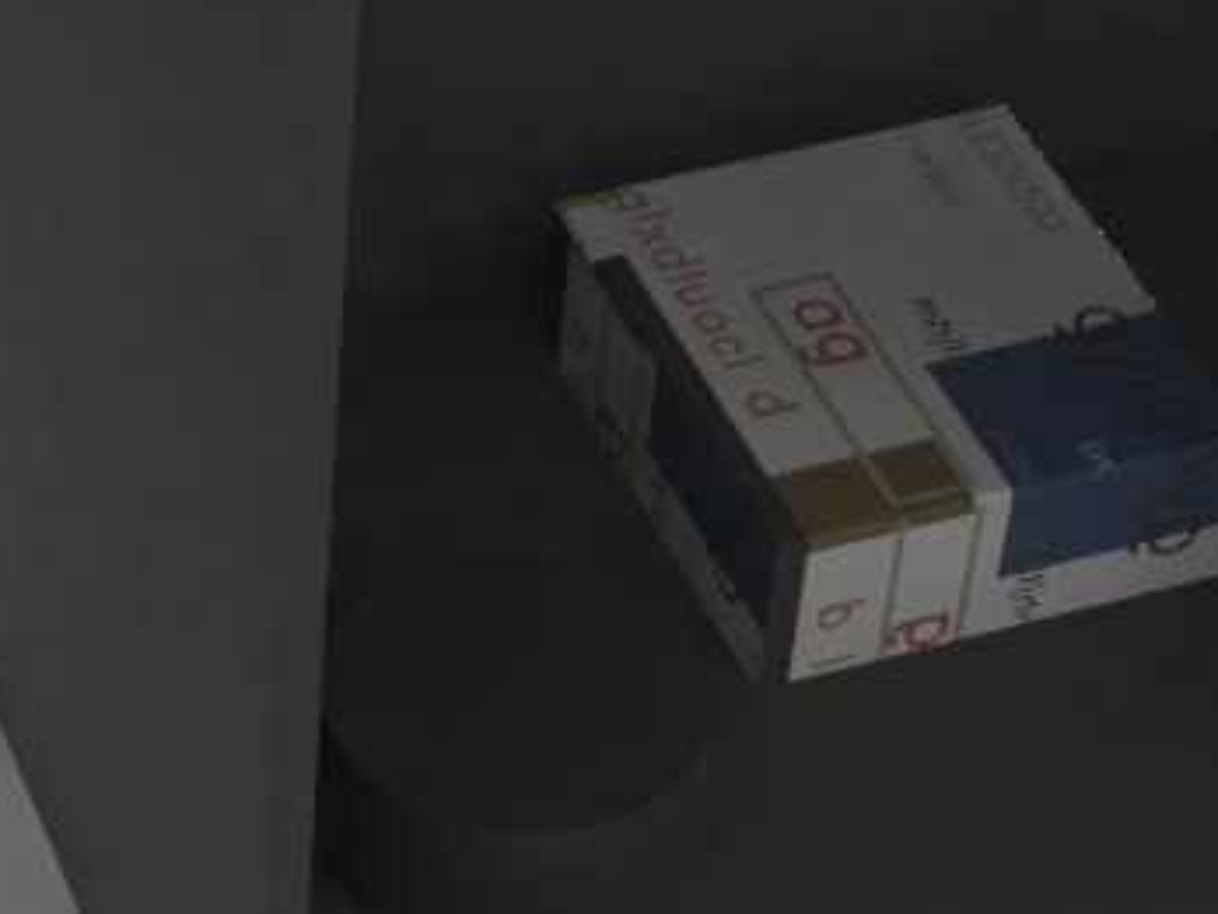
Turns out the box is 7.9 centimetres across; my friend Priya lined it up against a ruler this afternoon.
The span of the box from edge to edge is 7.9 centimetres.
